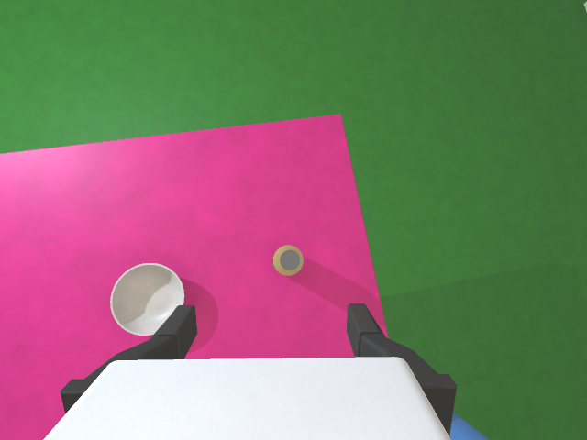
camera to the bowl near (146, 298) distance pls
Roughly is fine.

Roughly 49 centimeters from the viewpoint.

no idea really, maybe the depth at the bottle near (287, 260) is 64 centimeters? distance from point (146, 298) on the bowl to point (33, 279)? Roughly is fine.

19 centimeters or so.

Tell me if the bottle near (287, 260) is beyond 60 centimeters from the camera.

No.

